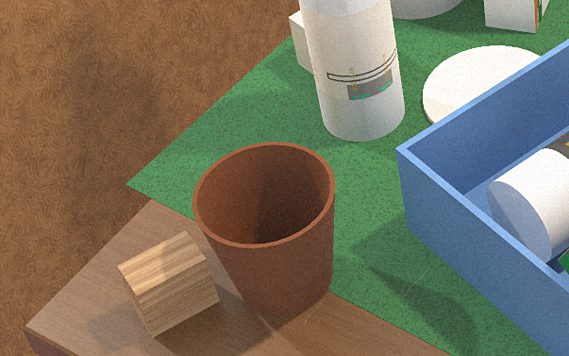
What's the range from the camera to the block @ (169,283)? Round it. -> The block @ (169,283) sits 0.84 m from the camera.
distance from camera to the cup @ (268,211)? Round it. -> The camera is separated from the cup @ (268,211) by 0.87 m.
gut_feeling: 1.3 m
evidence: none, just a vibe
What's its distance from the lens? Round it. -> The z-distance from the camera to the cup @ (268,211) is 0.87 m.
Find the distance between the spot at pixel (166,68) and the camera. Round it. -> The distance between the lens and the spot at pixel (166,68) is 1.38 m.
